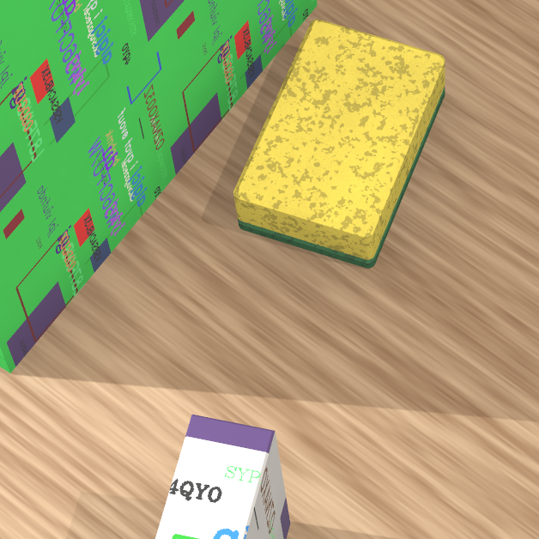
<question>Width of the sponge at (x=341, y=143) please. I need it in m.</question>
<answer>0.06</answer>
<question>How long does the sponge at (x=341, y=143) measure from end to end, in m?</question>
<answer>0.089</answer>
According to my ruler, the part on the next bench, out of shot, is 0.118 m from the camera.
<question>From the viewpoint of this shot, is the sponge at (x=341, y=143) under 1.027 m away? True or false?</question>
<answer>true</answer>
